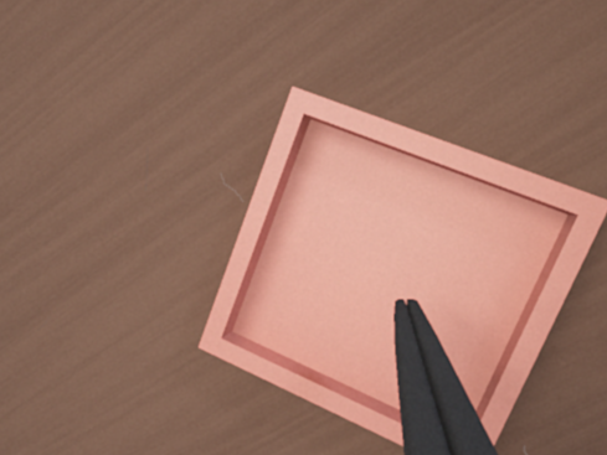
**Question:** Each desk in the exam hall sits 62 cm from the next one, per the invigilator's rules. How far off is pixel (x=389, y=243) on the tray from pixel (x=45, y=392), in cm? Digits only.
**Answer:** 15.7

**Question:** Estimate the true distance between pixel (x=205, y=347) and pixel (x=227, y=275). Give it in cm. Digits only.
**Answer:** 2.7

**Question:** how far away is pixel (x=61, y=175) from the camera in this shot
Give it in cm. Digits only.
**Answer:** 18.8

